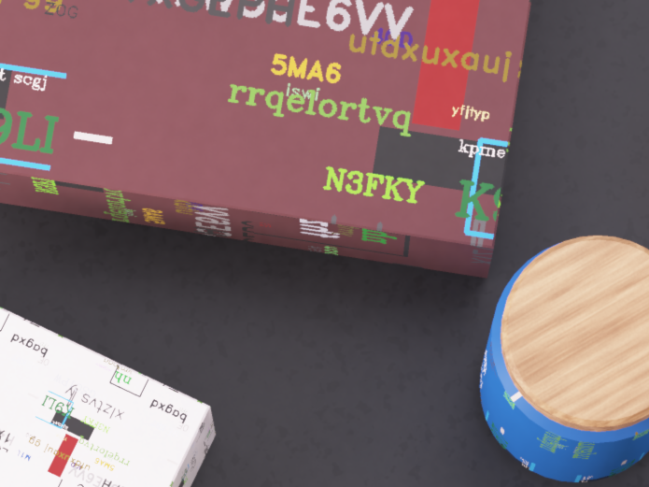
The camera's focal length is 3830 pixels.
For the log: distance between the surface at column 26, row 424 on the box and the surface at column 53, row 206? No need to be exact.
~0.1m
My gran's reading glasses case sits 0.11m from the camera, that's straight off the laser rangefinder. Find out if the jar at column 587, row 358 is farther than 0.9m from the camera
Yes
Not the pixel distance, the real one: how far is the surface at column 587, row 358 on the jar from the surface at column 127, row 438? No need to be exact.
~0.2m
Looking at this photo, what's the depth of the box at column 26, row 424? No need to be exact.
~1.4m
